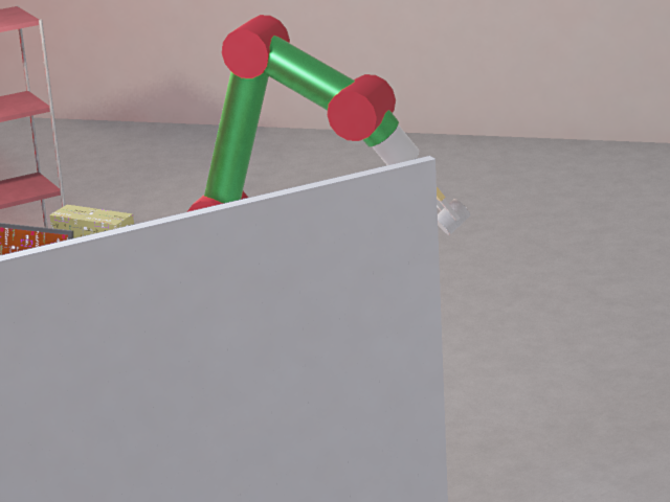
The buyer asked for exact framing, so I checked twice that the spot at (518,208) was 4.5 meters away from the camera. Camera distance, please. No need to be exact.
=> 4.5 meters
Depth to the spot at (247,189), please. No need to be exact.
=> 4.7 meters
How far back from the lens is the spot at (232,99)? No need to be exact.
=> 2.6 meters
